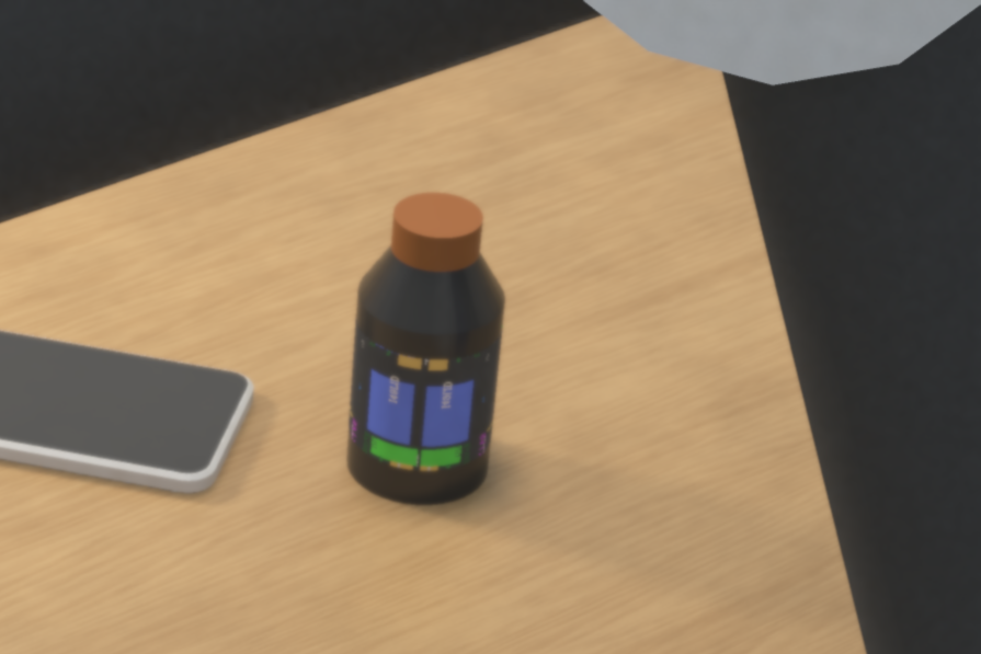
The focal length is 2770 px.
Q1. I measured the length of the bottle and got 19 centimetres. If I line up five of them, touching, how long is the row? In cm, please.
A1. That would be 95 centimetres.

